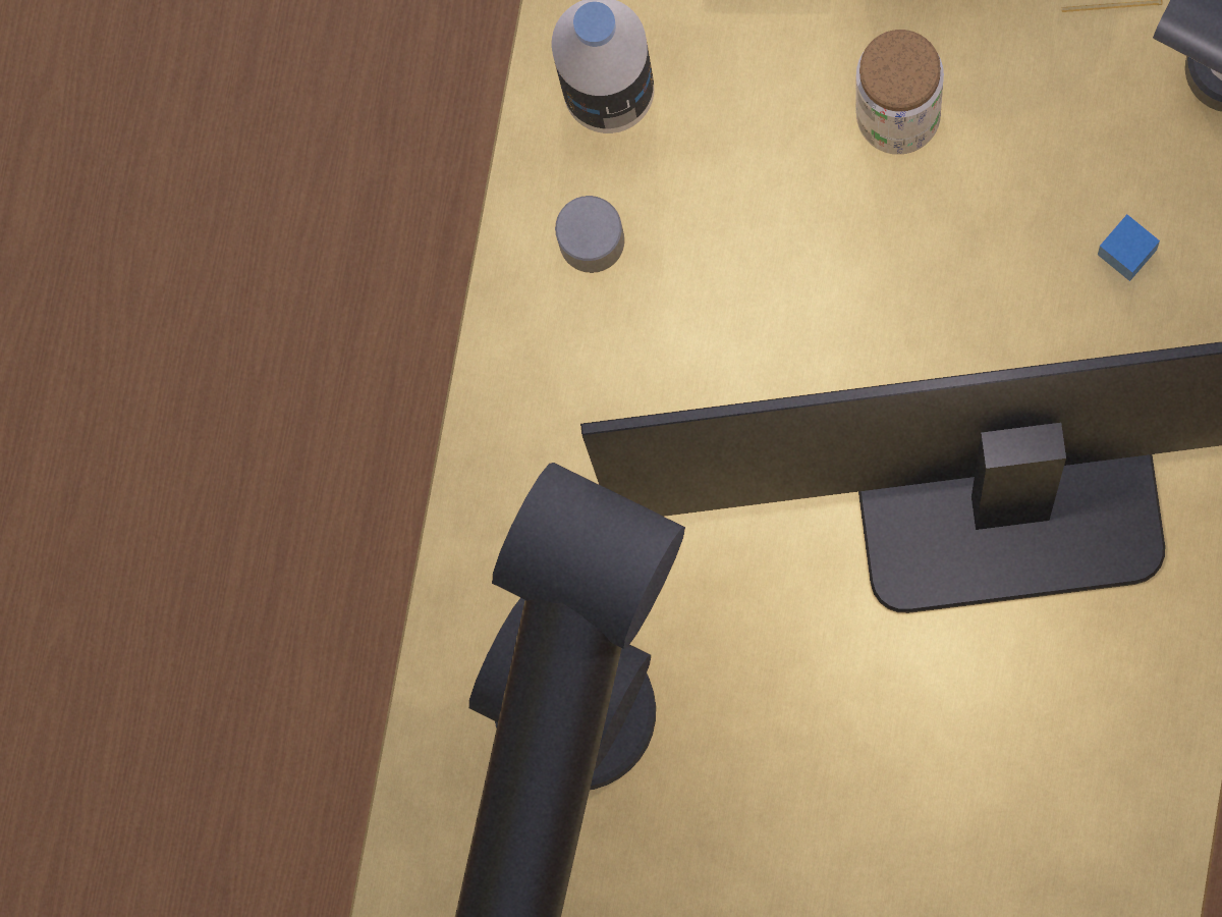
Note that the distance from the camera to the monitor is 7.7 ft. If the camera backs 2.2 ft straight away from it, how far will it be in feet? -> 9.9 ft
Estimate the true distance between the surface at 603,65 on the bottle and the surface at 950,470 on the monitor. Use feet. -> 0.9 ft
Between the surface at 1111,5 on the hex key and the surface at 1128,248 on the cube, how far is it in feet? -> 0.5 ft
